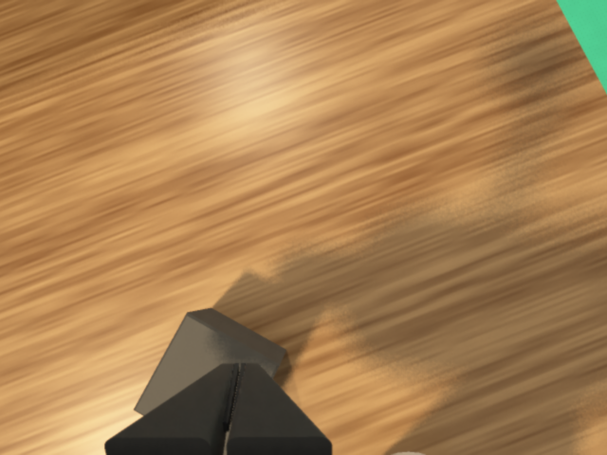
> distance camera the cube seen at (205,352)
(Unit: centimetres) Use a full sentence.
The cube seen at (205,352) sits 18.4 cm from the camera.
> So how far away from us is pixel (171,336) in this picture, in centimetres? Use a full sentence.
Along the camera's viewing axis, pixel (171,336) is 23.2 cm out.
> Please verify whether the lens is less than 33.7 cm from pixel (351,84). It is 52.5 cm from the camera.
no
